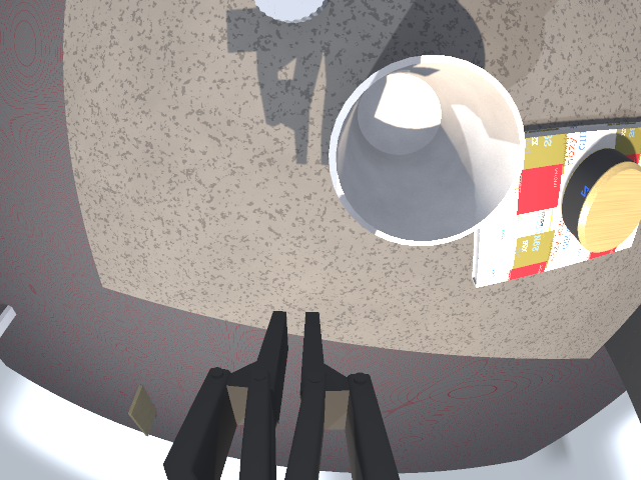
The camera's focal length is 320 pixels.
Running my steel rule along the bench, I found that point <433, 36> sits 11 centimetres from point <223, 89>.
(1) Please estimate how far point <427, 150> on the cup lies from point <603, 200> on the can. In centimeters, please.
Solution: approx. 11.1 centimetres
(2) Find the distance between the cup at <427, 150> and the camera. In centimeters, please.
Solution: approx. 15.5 centimetres
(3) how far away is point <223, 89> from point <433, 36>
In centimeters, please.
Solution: 11 centimetres
